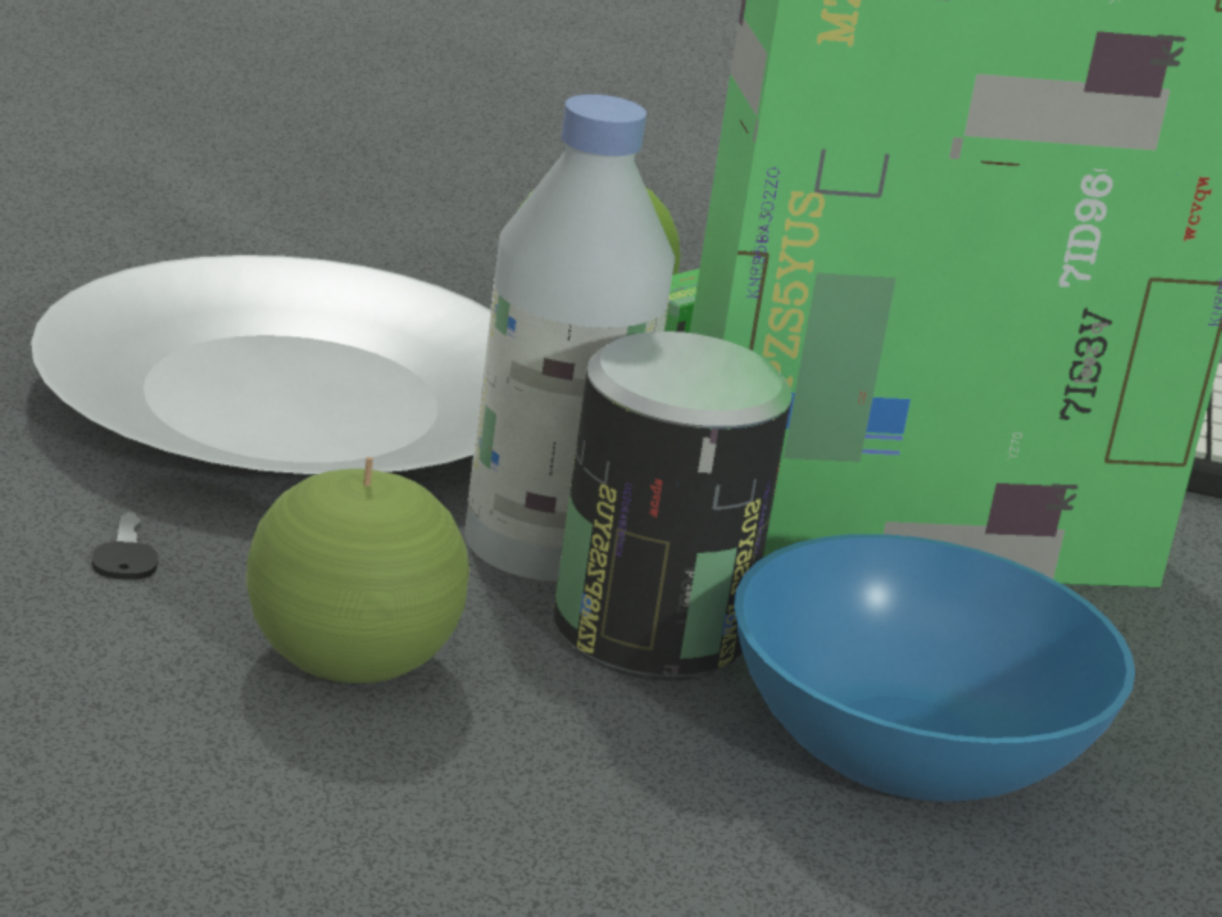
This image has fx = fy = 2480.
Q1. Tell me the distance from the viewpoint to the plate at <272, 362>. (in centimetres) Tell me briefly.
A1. Its depth is about 109.7 cm.

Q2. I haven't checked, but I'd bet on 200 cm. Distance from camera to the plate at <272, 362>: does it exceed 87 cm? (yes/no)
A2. Yes.

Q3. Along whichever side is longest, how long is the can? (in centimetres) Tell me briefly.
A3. That's around 12.6 cm.

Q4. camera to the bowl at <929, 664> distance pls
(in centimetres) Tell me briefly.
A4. 92.1 cm or so.

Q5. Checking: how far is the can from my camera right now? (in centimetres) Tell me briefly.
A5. Estimated at 86.9 cm.

